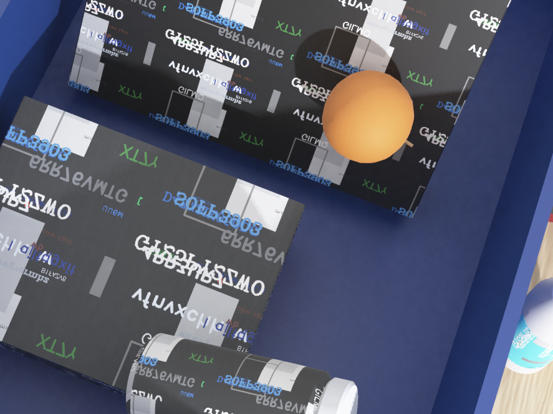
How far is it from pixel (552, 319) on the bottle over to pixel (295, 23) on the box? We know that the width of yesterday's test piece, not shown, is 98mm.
~277mm.
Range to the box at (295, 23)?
~908mm.
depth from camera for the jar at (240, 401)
~784mm.
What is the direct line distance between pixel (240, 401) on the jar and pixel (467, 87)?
~287mm.
